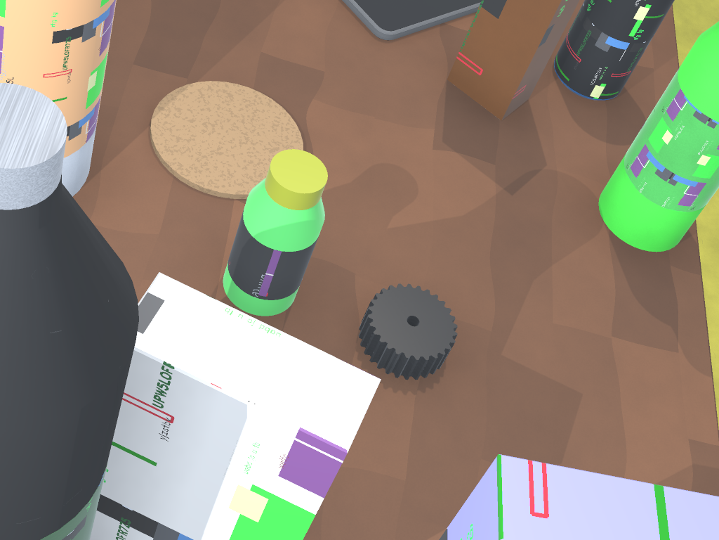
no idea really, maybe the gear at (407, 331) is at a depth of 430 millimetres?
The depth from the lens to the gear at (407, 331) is 695 millimetres.
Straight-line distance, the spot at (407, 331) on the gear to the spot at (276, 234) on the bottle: 98 millimetres.
